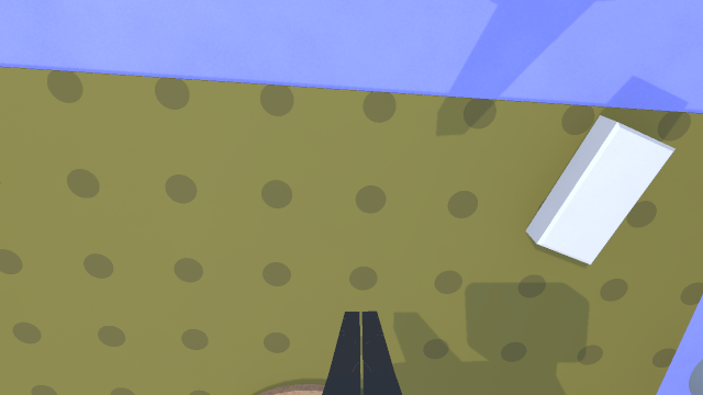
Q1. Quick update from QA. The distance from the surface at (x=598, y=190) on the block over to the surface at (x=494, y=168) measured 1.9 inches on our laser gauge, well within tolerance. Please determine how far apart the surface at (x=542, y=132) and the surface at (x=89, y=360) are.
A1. 11.4 inches.

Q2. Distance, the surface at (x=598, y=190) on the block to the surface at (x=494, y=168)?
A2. 1.9 inches.

